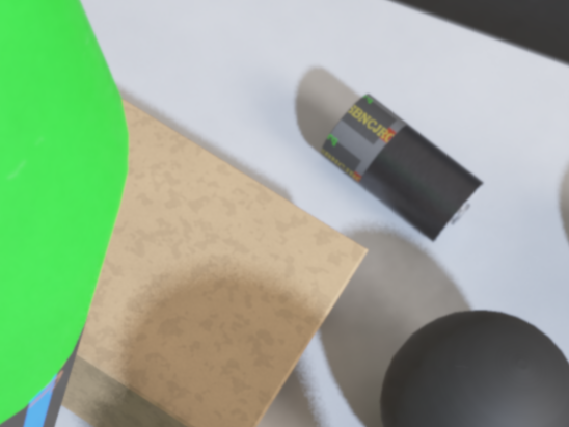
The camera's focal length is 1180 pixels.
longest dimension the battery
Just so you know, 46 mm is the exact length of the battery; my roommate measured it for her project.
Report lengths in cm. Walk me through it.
Real span = 4.6 cm (given)
No estimate is needed, so the answer is 4.6 cm.
